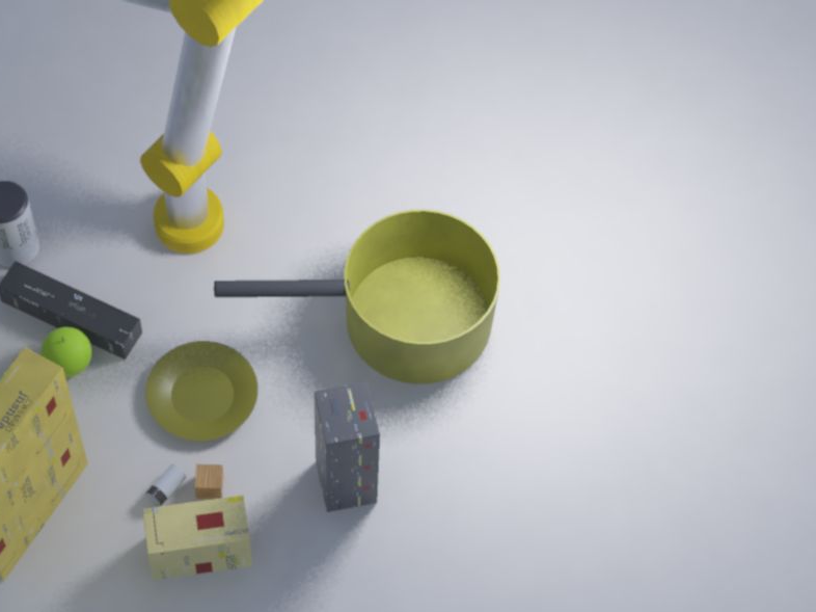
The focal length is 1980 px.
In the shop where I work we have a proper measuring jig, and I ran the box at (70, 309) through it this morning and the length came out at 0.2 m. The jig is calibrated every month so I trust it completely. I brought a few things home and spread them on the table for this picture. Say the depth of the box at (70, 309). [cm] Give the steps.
Real size = 20.0 cm, as given
Opposite edges: (3, 278), (136, 340)
Size in pixels = sqrt((136 - 3)**2 + (340 - 278)**2) = 147 px
Depth = focal length * real size / size in pixels = 1980 * 20.0 / 147 = 269.4 cm
